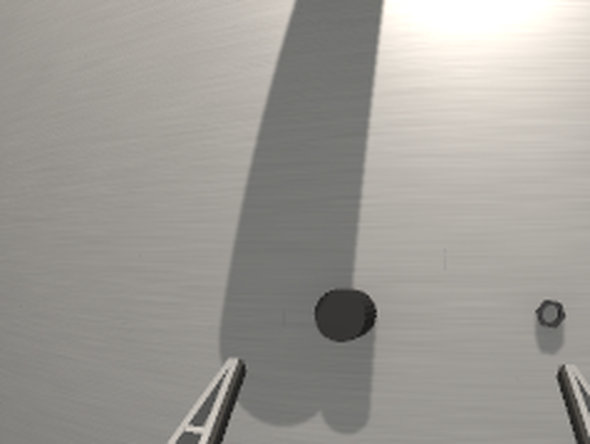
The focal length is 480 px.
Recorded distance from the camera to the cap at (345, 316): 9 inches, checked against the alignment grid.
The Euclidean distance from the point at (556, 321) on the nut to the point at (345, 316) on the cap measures 4 inches.
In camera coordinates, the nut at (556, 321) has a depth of 8 inches.
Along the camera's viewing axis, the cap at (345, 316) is 9 inches out.
